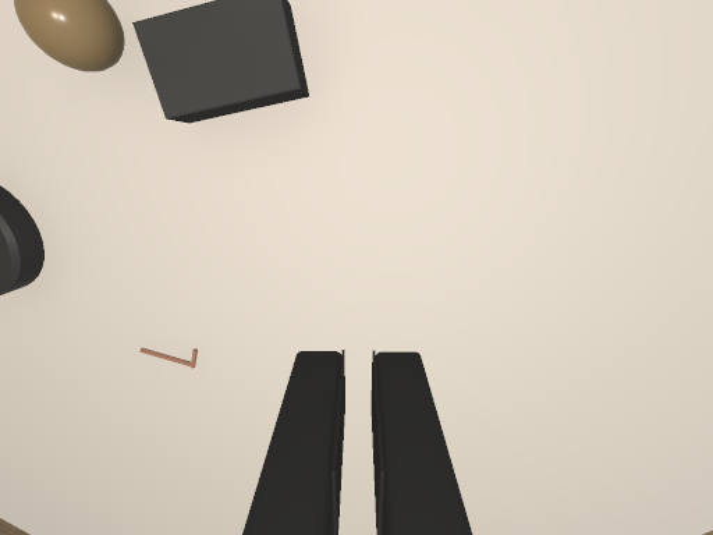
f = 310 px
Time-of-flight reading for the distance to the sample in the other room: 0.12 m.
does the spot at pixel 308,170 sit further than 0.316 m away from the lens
Nope
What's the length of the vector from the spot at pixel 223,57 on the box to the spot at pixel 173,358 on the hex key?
The spot at pixel 223,57 on the box and the spot at pixel 173,358 on the hex key are 0.223 m apart.
